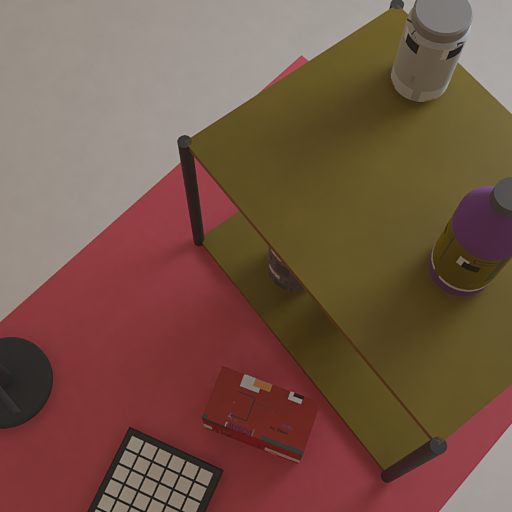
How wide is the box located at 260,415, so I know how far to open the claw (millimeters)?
Measured across, the box located at 260,415 comes to 79 mm.
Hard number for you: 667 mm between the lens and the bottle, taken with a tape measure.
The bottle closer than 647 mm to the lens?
no
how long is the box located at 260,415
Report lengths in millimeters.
Along its longest axis, the box located at 260,415 measures 132 mm.
